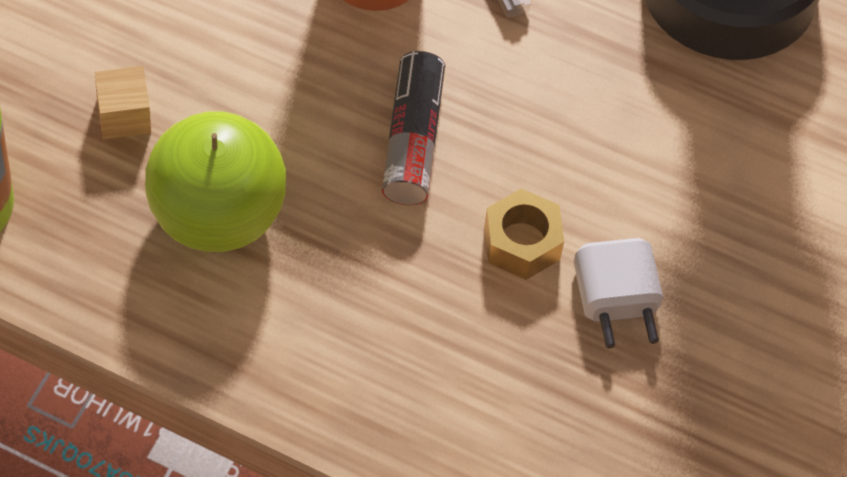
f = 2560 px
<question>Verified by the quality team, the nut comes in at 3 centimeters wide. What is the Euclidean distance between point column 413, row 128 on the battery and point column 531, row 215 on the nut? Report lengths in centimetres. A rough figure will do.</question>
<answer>It comes to 6 centimeters.</answer>
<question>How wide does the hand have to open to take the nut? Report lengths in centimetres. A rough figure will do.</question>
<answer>3 centimeters wide.</answer>
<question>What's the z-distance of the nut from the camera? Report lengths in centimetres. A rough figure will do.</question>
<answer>The camera is 99 centimeters from the nut.</answer>
